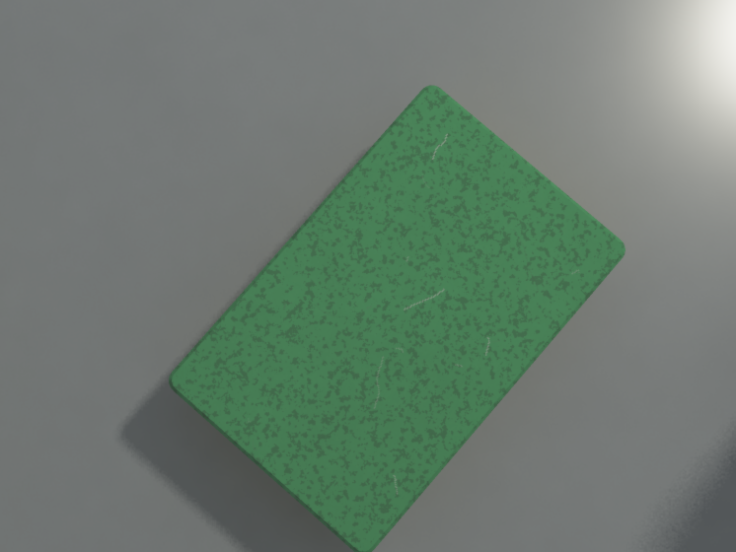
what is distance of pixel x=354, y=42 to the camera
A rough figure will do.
It's 34 cm away.
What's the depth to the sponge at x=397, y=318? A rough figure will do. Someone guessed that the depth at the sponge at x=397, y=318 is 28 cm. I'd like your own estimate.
The sponge at x=397, y=318 sits about 30 cm away.
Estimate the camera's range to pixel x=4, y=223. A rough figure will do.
It's 33 cm away.
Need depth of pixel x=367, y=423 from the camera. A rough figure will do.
30 cm, roughly.
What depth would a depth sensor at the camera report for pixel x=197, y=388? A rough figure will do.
That's 30 cm.
